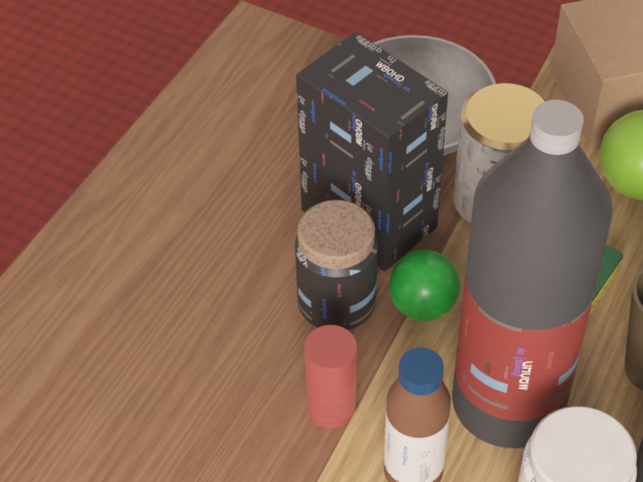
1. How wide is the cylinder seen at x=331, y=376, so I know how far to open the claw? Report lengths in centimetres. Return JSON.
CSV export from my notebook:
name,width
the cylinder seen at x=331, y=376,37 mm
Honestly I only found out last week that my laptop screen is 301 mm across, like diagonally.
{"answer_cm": 3.7}
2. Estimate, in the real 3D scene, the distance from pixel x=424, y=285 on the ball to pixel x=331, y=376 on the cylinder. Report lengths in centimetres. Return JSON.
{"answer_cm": 12.1}
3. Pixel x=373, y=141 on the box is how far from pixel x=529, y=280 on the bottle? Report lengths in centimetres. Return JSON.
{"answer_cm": 21.3}
